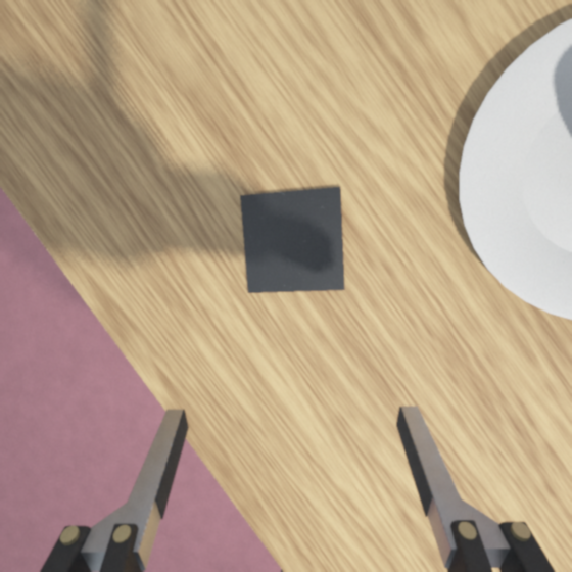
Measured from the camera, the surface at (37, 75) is 10.4 inches away.
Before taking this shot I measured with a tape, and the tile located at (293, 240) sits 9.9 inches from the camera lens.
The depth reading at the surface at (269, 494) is 11.5 inches.
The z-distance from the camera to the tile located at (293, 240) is 9.9 inches.
